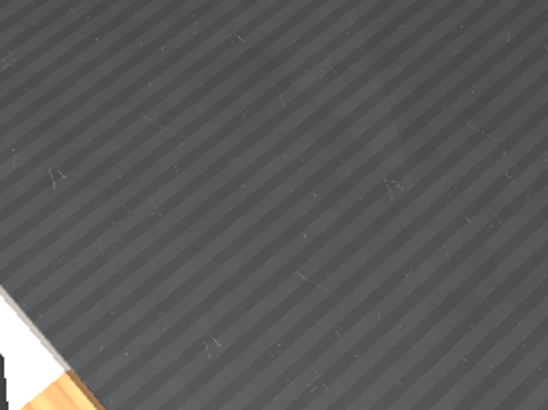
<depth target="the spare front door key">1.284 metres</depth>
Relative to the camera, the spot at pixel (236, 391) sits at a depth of 0.962 metres.
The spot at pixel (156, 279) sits 1.018 metres from the camera.
